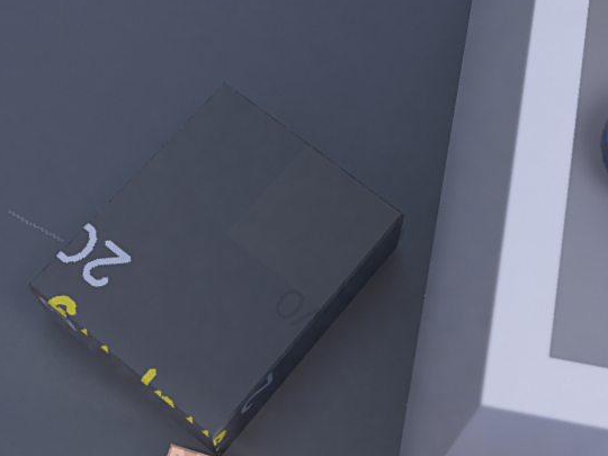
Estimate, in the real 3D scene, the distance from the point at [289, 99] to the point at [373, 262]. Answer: 6.8 cm
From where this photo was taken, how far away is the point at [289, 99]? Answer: 35.8 cm
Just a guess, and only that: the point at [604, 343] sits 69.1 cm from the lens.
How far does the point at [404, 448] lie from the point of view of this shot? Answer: 29.5 cm
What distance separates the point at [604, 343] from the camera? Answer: 32.4 cm
